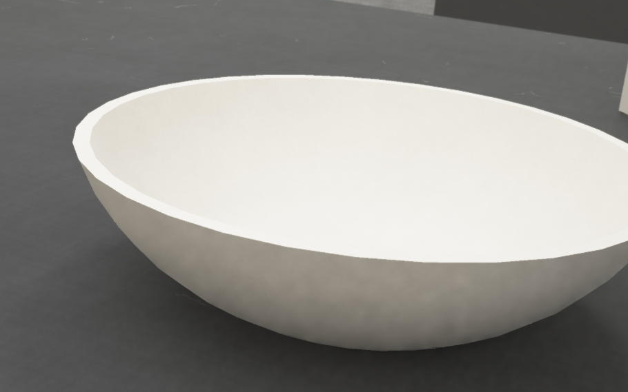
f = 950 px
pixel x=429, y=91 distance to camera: 23.8 centimetres
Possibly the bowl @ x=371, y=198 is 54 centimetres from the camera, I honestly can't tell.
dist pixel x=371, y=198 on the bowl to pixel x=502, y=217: 3.2 centimetres
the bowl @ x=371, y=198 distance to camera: 23.1 centimetres
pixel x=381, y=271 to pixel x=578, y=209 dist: 8.2 centimetres
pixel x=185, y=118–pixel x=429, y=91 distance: 6.2 centimetres
